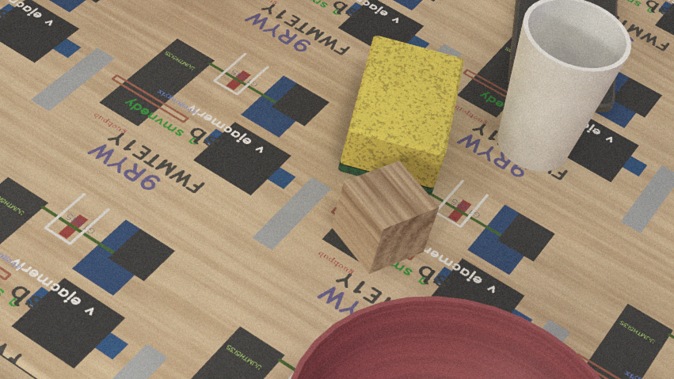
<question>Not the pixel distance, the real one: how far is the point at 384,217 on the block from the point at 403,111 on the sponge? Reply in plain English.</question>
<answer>The distance is about 9.6 cm.</answer>
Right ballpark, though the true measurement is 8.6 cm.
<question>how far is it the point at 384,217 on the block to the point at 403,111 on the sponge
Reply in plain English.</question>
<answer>It comes to 8.6 cm.</answer>
